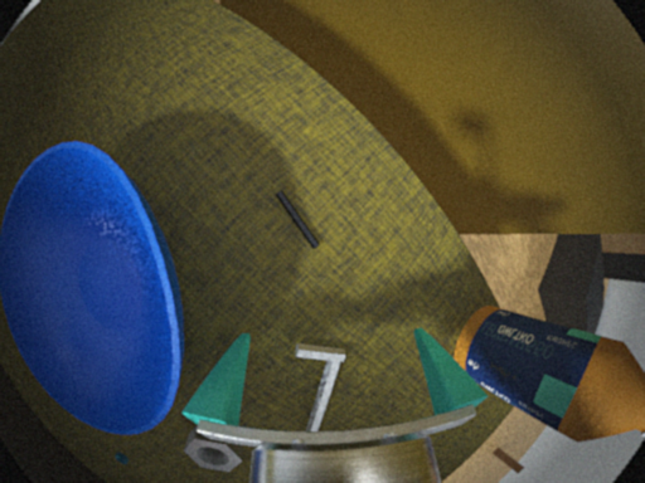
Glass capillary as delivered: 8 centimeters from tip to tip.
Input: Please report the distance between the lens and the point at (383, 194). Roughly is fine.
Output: roughly 15 centimeters
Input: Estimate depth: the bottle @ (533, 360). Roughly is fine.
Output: roughly 9 centimeters
